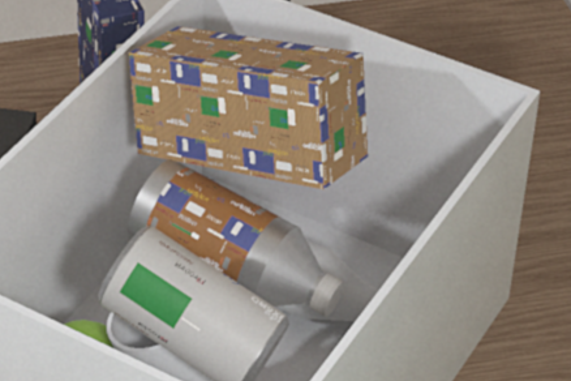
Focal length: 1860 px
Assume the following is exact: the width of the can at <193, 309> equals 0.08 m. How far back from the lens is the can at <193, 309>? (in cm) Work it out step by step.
Real size ≈ 8.0 cm (given)
Opposite edges: (166, 349), (218, 270)
Apparent size = √((218 − 166)² + (349 − 270)²) = 95 px
Depth = focal length × real size / apparent size = 1860 × 8.0 / 95 = 156.6 cm
